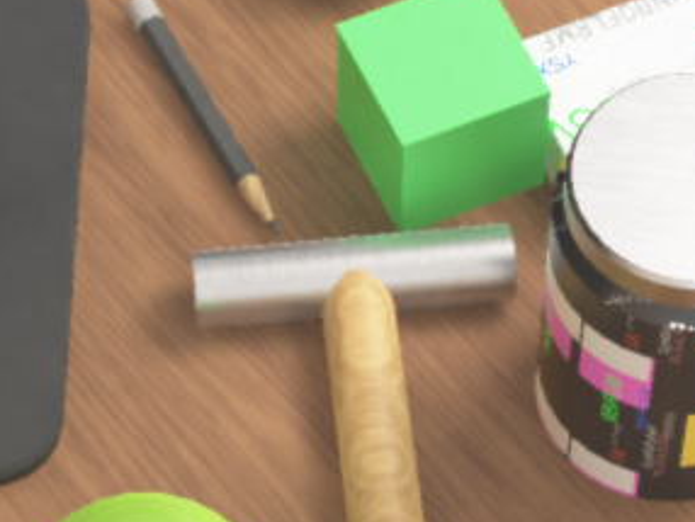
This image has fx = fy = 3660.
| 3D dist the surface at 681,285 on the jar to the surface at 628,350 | 4.1 centimetres. |
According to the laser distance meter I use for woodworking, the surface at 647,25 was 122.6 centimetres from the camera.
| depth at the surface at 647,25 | 122.6 centimetres. |
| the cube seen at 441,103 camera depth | 117.8 centimetres. |
